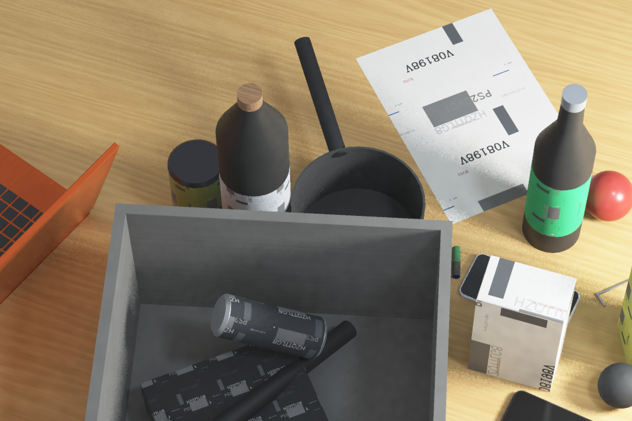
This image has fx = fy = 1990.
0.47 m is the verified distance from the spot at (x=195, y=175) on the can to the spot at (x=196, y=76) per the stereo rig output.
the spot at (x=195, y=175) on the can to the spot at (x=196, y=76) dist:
0.47 m.
